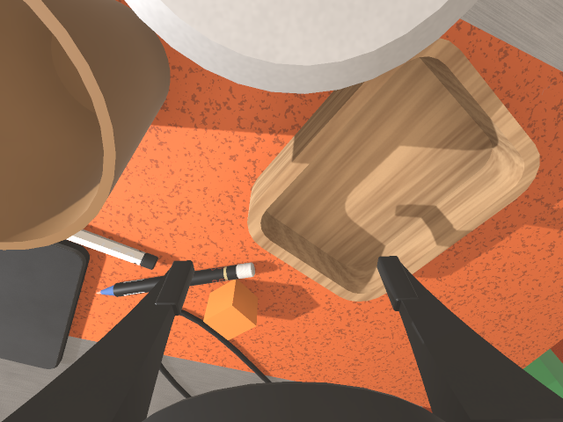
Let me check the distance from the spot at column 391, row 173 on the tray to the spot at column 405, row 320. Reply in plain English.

Going straight from the spot at column 391, row 173 on the tray to the spot at column 405, row 320 covers 3.9 inches.

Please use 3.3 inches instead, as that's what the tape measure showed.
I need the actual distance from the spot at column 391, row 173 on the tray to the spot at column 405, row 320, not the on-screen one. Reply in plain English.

In the real scene, the spot at column 391, row 173 on the tray and the spot at column 405, row 320 are separated by 3.3 inches, point to point.

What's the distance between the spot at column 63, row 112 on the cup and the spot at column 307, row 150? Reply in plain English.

Measured in 3D, the distance from the spot at column 63, row 112 on the cup to the spot at column 307, row 150 is 4 inches.

